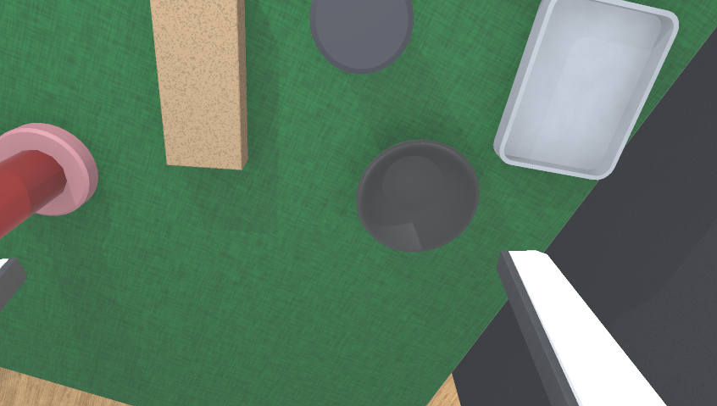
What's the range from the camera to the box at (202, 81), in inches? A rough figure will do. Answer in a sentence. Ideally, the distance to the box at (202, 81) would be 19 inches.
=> The box at (202, 81) sits 15 inches from the camera.
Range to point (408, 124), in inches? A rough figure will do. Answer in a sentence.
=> The distance from the camera to point (408, 124) is 17 inches.
